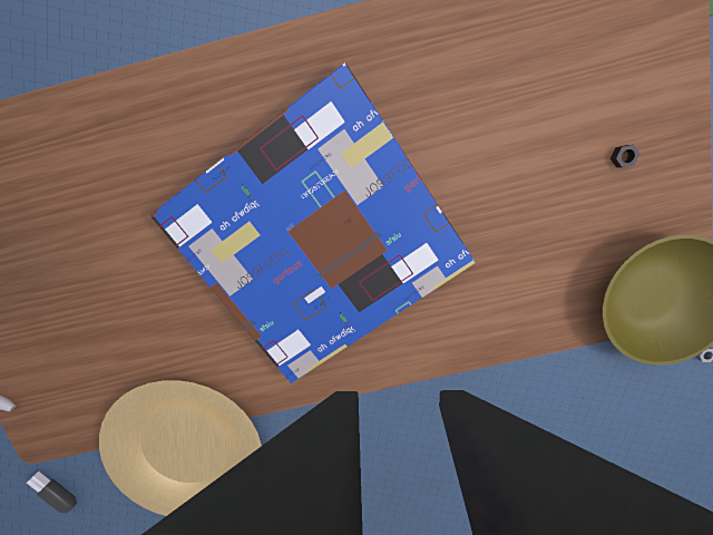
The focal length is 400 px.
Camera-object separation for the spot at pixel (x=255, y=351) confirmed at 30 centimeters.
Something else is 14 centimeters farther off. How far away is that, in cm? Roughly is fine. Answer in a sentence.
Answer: It works out to 44 centimeters.
